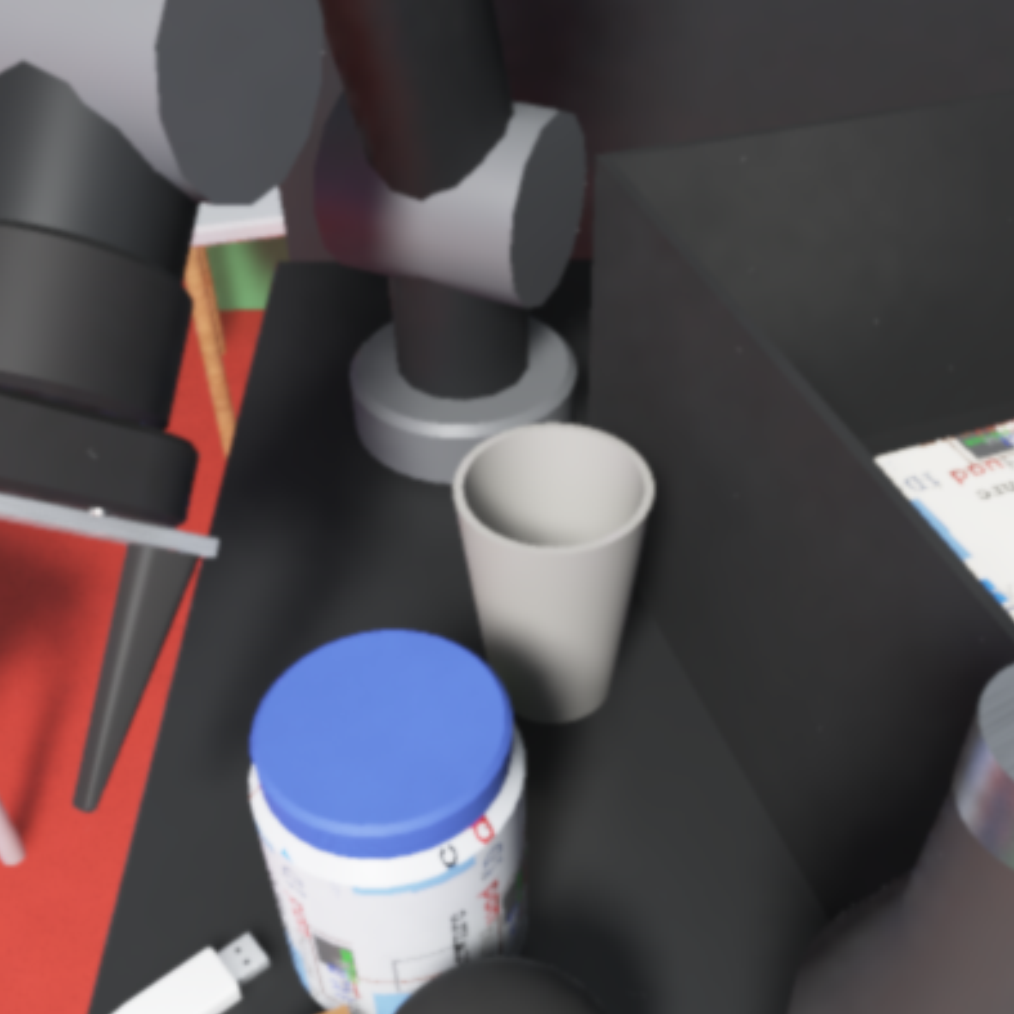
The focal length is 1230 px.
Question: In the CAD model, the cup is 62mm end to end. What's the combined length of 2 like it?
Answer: That comes to 124mm.

